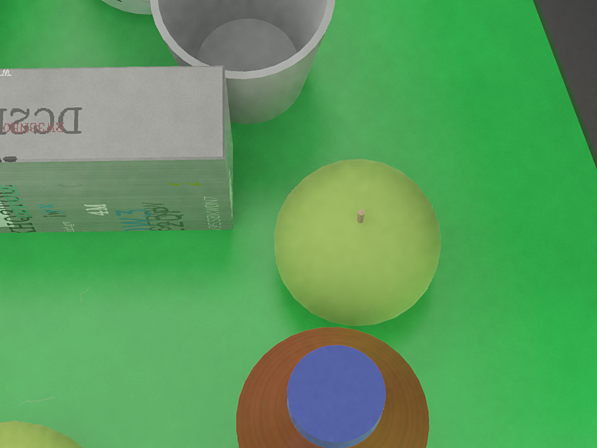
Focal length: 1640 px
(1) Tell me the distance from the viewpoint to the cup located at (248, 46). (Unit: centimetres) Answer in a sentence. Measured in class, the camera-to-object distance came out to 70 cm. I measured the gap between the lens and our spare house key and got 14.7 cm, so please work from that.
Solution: The camera sees the cup located at (248, 46) at a depth of 70 centimetres.
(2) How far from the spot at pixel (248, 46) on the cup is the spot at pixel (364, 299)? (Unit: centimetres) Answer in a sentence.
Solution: From the spot at pixel (248, 46) on the cup to the spot at pixel (364, 299) it is 13.8 centimetres.
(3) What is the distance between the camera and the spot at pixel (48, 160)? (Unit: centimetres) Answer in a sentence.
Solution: The z-distance from the camera to the spot at pixel (48, 160) is 59.4 centimetres.
